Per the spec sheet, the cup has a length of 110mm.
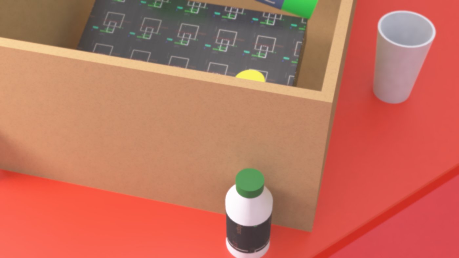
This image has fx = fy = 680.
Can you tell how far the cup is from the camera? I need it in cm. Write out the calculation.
Physical size ~ 11.0 cm (as stated)
Endpoints: (377, 97), (413, 12)
Size in pixels = sqrt((413 - 377)**2 + (97 - 12)**2) = 92 px
Depth = focal length * physical size / size in pixels = 680 * 11.0 / 92 = 81.3 cm
